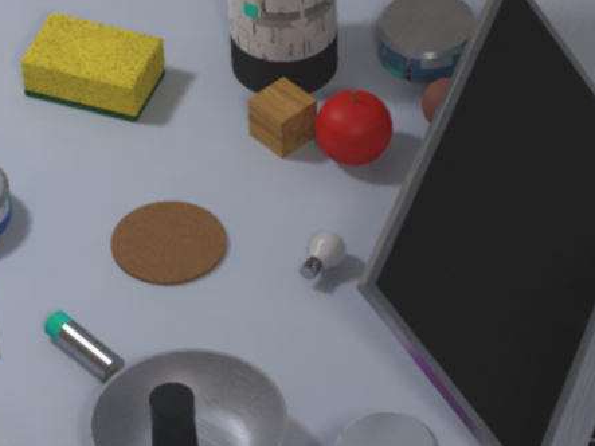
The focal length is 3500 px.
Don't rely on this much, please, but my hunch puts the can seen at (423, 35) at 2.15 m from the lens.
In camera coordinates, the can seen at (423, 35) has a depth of 2.86 m.
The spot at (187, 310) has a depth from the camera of 2.69 m.
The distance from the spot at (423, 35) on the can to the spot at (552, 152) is 0.24 m.
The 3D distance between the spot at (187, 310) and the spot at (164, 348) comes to 0.04 m.
